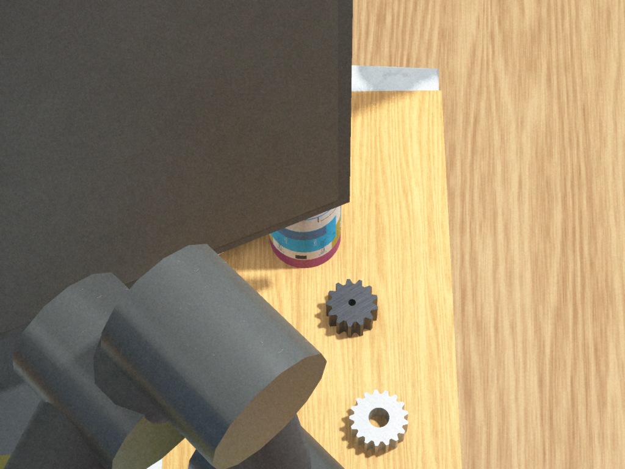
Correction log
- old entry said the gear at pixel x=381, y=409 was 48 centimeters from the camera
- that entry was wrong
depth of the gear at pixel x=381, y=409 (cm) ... 101.2
